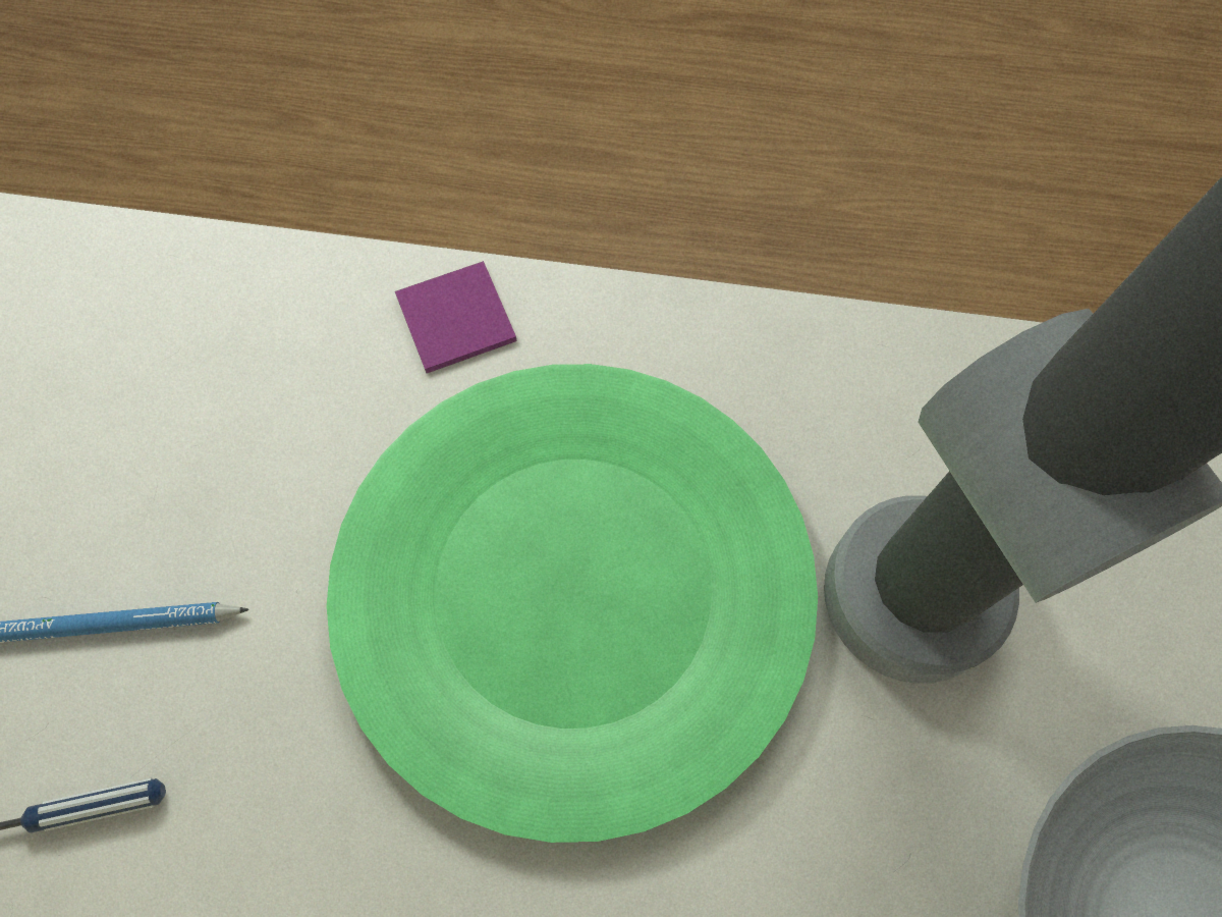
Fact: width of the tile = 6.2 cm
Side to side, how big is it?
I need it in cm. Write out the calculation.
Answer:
Real size = 6.2 cm (from the question)
There's nothing to calculate: the width is 6.2 cm.
